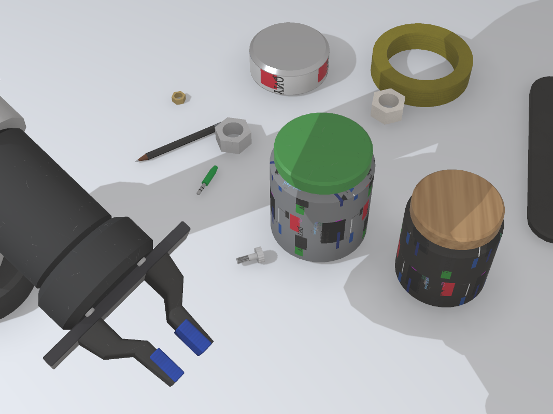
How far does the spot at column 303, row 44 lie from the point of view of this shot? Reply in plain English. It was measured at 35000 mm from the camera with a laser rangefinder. It looks closer to 867 mm, so I'd double-check that 35000 mm.
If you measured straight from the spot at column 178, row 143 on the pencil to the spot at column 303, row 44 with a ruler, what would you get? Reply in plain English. Looks like 173 mm.
